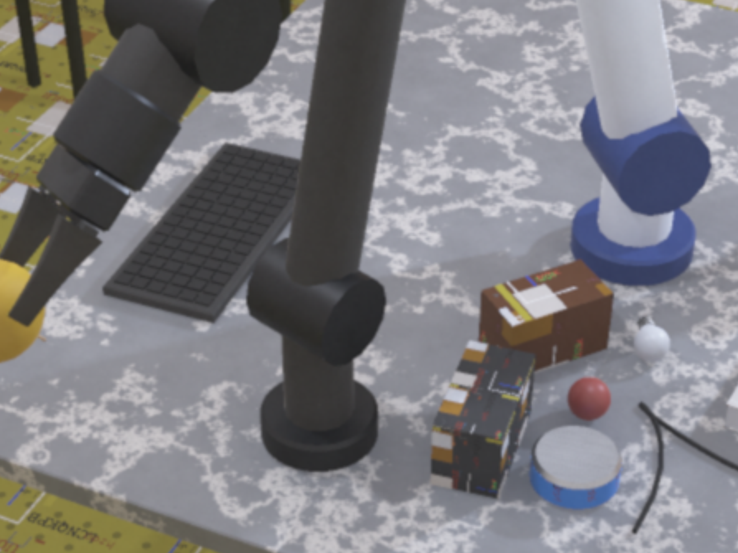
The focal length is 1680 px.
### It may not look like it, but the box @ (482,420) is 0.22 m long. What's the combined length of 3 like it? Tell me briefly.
It works out to 0.66 m.

